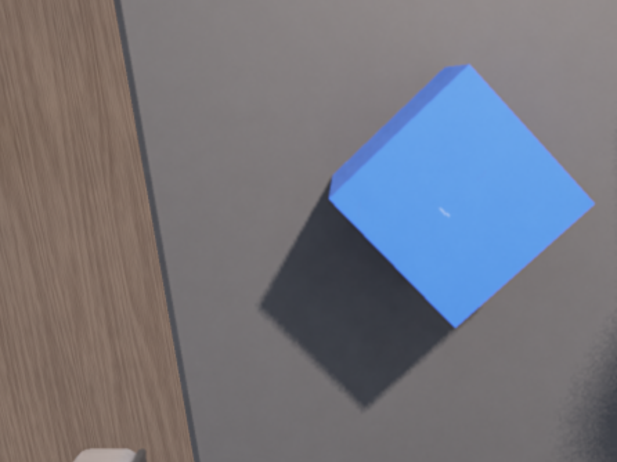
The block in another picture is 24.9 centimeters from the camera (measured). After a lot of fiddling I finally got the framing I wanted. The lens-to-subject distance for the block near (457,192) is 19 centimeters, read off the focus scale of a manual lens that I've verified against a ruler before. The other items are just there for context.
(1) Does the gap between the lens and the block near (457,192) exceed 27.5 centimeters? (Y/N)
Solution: N.
